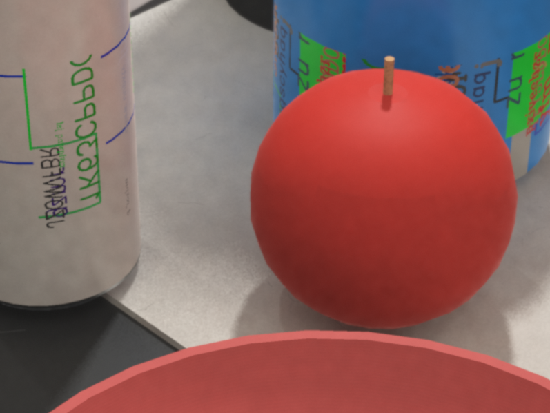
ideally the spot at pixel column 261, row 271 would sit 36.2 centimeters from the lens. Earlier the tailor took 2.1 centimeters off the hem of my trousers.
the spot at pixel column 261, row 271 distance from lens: 48.8 centimeters
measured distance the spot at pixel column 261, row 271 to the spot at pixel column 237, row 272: 0.7 centimeters
